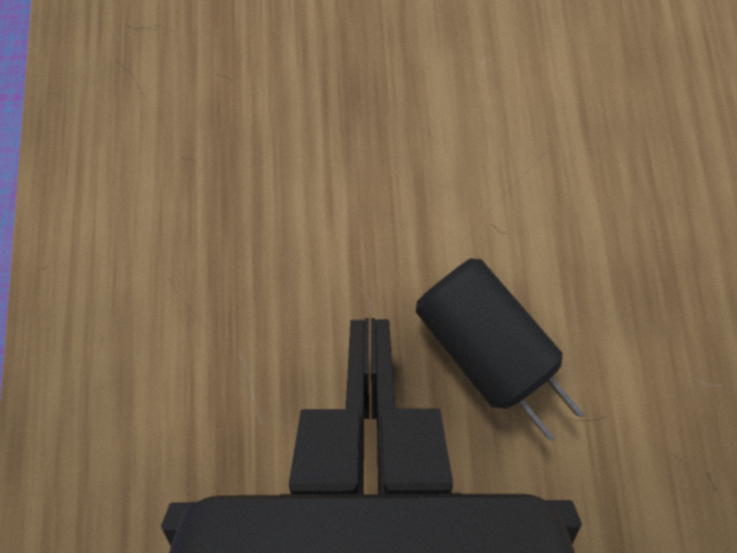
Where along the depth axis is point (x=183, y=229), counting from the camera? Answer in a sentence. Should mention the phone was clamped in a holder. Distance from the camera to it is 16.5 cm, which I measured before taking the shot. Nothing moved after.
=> The camera sees point (x=183, y=229) at a depth of 16.5 cm.
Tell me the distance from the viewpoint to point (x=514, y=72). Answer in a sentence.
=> Seen from the camera, point (x=514, y=72) lies at a depth of 16 cm.
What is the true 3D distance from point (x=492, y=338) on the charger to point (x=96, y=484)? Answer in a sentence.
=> The vector from point (x=492, y=338) on the charger to point (x=96, y=484) has a length of 14.5 cm.
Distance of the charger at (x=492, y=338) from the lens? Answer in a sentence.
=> The camera sees the charger at (x=492, y=338) at a depth of 12.5 cm.
